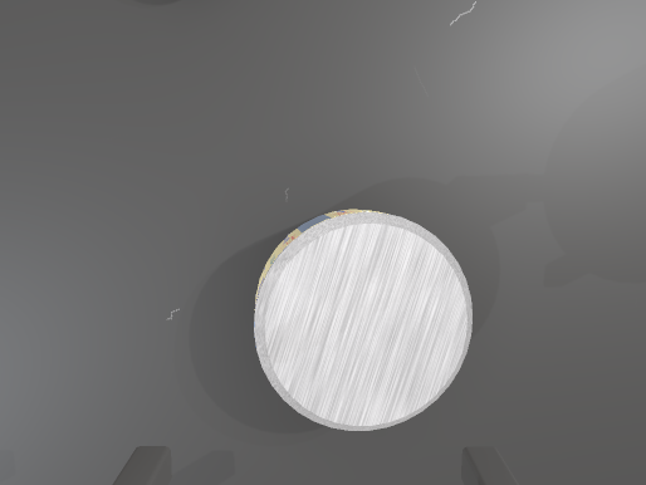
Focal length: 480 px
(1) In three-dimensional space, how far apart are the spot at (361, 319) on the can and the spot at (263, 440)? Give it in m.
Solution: 0.081 meters
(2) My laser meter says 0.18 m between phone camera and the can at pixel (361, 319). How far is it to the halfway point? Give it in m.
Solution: 0.09 meters
